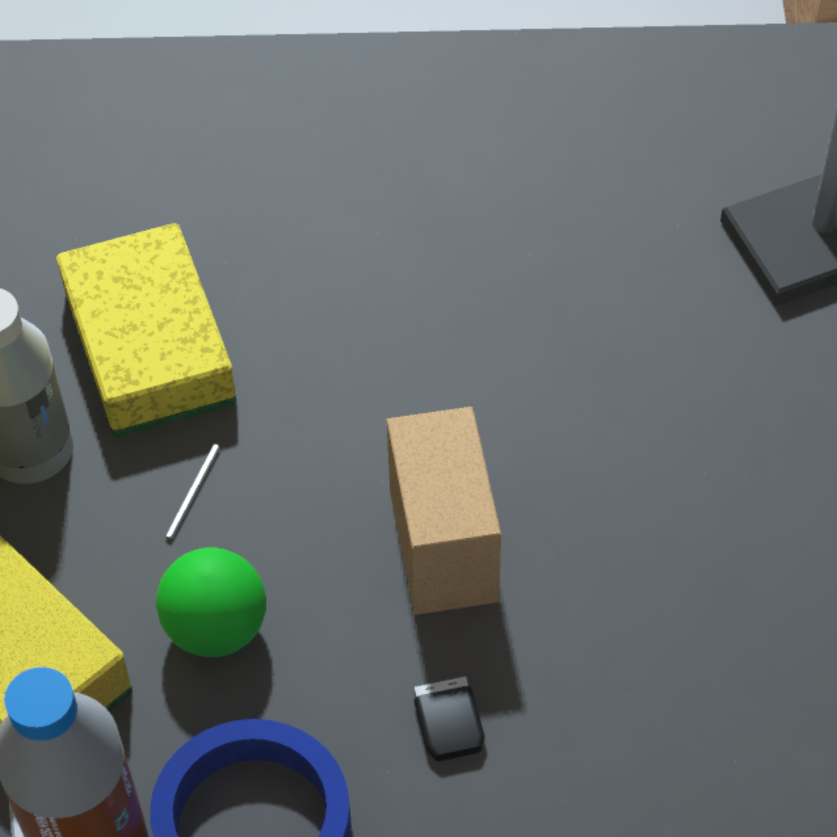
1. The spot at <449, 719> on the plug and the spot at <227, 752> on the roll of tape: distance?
The segment joining the spot at <449, 719> on the plug and the spot at <227, 752> on the roll of tape has a length of 11.4 cm.
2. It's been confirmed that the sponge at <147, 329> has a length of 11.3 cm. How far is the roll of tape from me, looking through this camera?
The distance between the lens and the roll of tape is 108.3 cm.
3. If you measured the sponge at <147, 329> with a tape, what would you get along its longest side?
The overall length of the sponge at <147, 329> works out to 11.3 cm.
